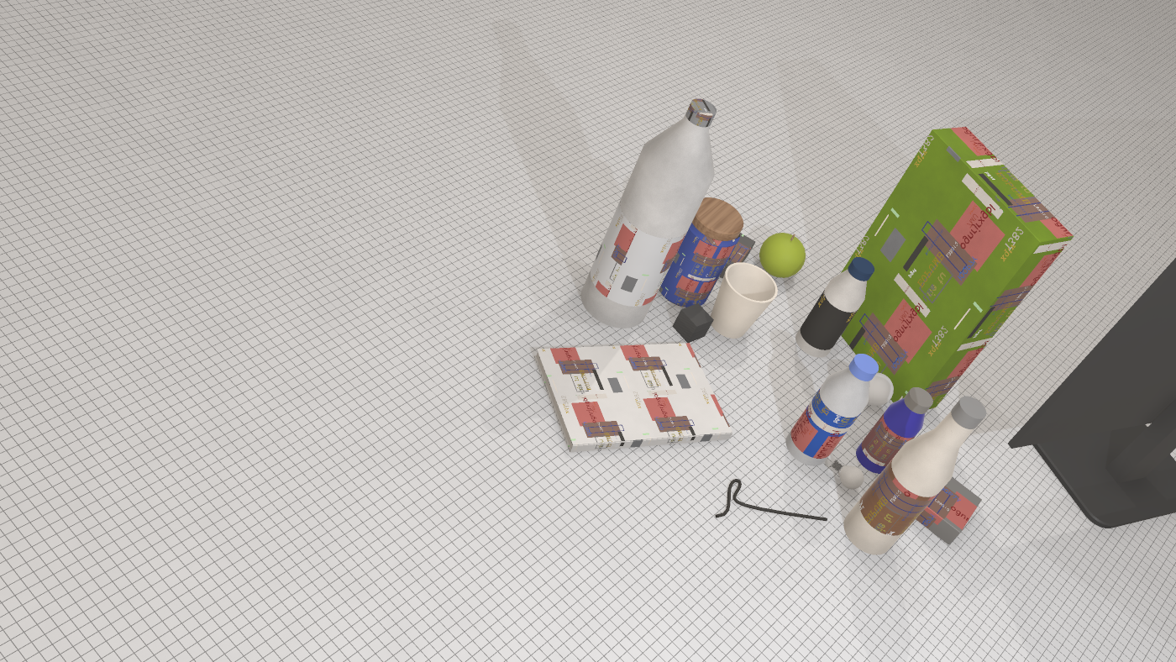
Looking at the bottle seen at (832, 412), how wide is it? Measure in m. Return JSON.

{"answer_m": 0.05}

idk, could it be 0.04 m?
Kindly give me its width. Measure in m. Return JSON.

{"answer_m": 0.05}

